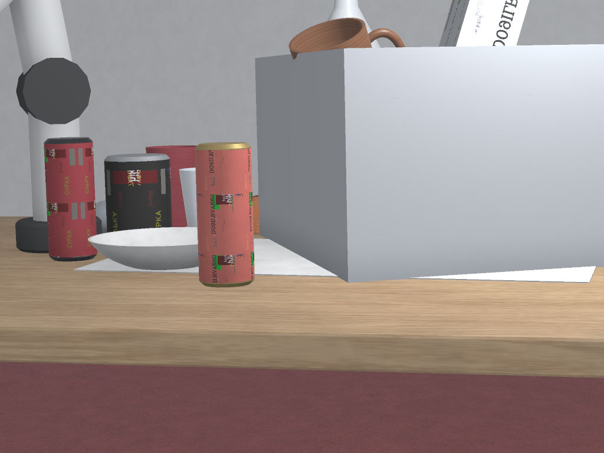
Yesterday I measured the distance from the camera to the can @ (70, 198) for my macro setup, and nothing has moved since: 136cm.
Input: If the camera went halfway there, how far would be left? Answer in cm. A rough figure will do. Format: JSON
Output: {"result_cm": 68}
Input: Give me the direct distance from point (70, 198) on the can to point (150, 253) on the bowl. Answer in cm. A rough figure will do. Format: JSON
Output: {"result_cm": 16}
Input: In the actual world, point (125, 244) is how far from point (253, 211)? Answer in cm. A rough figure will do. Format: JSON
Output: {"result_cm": 25}
